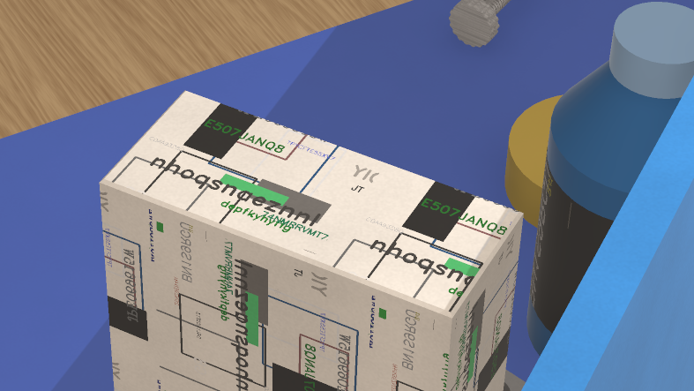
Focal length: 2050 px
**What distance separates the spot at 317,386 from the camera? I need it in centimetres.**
~47.1 centimeters.

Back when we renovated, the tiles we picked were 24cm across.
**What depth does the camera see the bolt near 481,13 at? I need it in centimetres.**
~78.5 centimeters.

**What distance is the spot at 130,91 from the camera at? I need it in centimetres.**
~207 centimeters.

